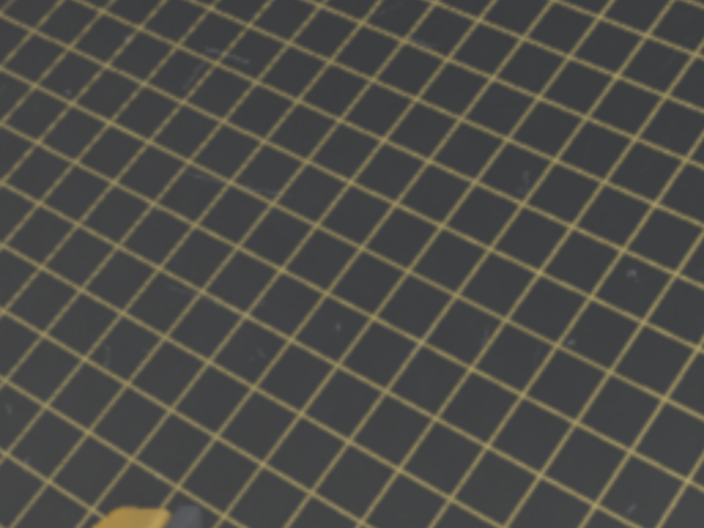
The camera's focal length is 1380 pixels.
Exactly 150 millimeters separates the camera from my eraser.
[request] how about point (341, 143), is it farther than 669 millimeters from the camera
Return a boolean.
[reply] false
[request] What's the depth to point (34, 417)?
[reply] approx. 419 millimeters
